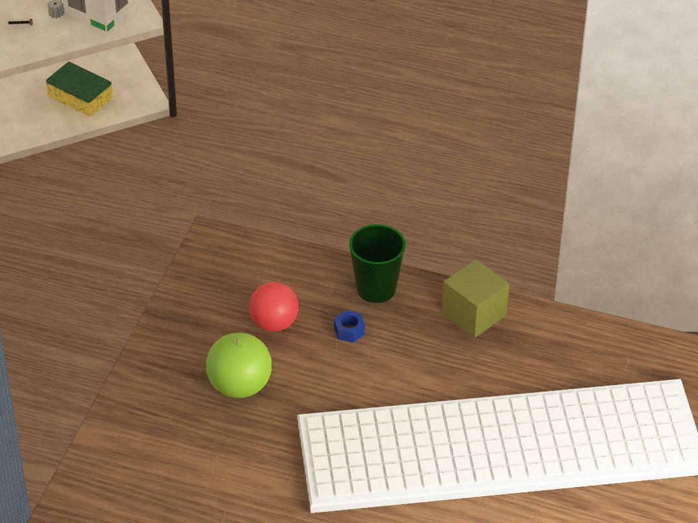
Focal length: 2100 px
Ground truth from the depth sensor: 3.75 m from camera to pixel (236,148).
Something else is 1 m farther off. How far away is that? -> 4.75 m.
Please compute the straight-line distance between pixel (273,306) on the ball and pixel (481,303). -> 0.24 m.
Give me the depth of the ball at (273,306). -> 2.39 m.
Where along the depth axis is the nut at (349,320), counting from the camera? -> 2.43 m.
